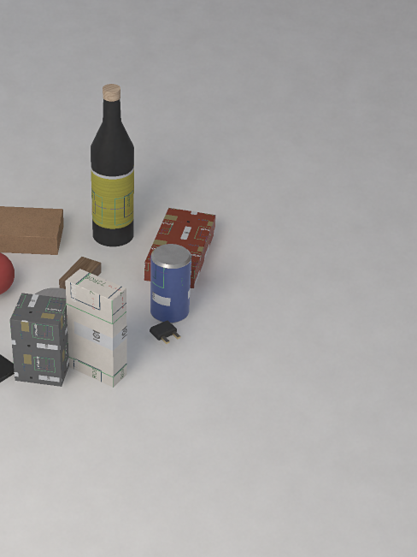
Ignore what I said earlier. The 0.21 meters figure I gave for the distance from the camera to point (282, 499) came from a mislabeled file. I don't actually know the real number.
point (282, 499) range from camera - 1.58 meters
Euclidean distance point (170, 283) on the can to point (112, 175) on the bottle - 0.25 meters
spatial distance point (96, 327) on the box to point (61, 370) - 0.09 meters
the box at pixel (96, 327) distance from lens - 1.69 meters
